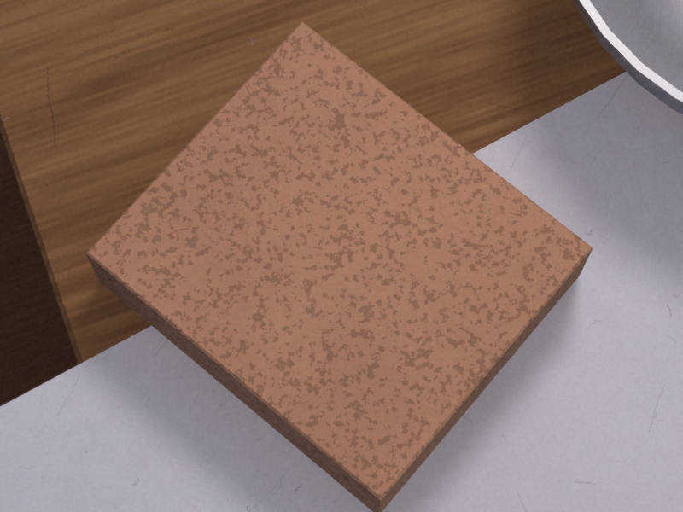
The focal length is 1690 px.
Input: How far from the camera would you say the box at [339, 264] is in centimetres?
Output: 56 centimeters
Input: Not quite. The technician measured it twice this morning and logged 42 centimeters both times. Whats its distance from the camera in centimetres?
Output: 42 centimeters
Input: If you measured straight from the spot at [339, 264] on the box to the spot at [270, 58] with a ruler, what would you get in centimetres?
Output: 6 centimeters
